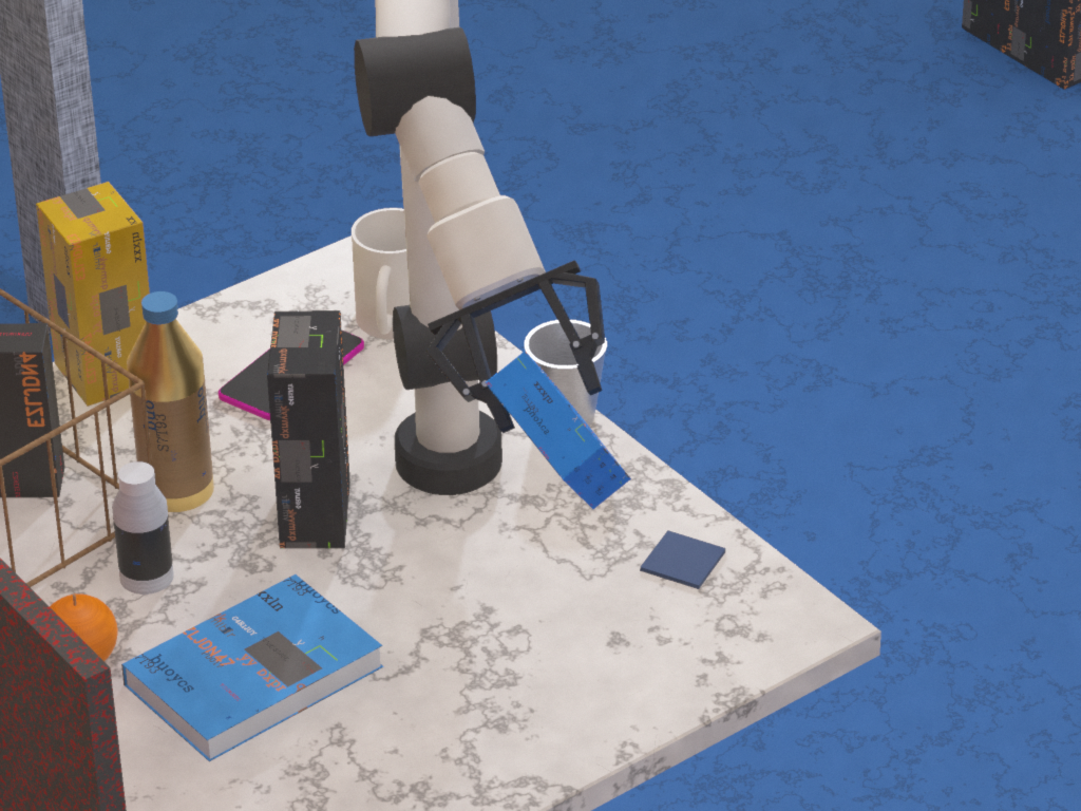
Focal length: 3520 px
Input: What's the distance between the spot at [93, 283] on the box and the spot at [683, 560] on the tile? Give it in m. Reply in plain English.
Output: My estimate is 0.58 meters.
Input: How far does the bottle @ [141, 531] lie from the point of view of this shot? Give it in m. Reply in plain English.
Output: Maybe 2.94 meters.
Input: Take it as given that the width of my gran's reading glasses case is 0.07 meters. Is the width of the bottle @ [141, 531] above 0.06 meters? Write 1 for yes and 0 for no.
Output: 0
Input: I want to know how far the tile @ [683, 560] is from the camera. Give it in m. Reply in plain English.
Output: The depth is 3 meters.
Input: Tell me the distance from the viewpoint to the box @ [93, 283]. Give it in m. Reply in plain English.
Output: Estimated at 3.12 meters.
